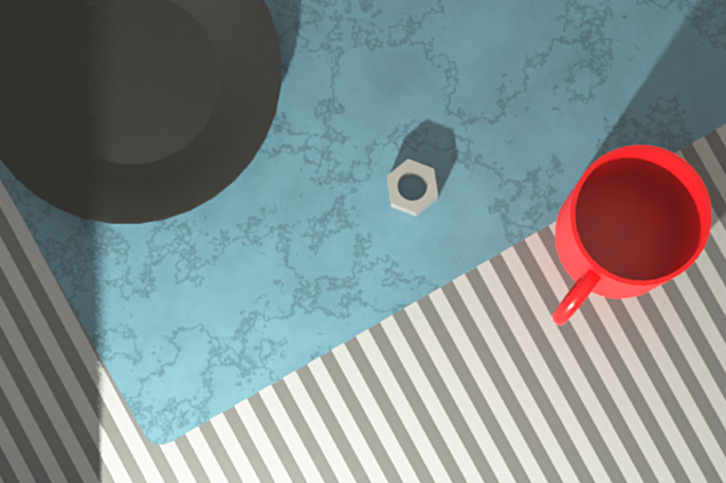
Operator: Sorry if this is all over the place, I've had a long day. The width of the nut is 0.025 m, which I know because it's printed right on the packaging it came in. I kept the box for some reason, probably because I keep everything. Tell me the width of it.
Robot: 0.025 m
